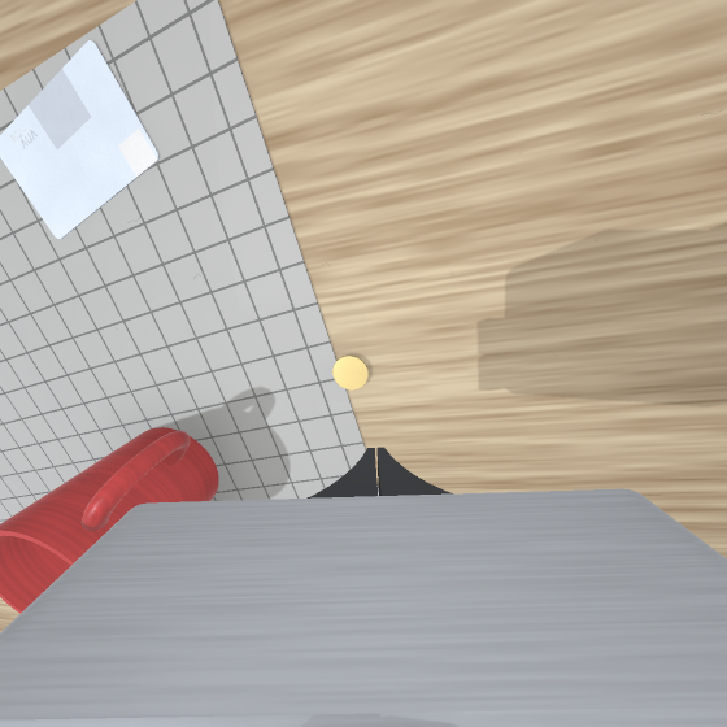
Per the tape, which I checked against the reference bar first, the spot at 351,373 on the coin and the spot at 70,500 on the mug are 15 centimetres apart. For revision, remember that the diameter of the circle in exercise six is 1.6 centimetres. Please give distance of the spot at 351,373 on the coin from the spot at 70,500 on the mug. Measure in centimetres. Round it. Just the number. 15
